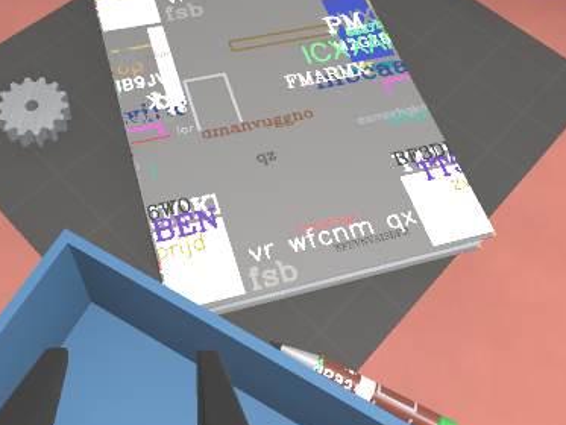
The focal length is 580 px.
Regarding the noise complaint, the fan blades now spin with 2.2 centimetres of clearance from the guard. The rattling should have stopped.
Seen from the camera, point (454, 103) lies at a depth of 36.2 centimetres.
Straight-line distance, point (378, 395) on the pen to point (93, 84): 22.4 centimetres.
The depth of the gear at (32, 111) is 29.9 centimetres.
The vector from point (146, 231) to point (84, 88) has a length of 9.9 centimetres.
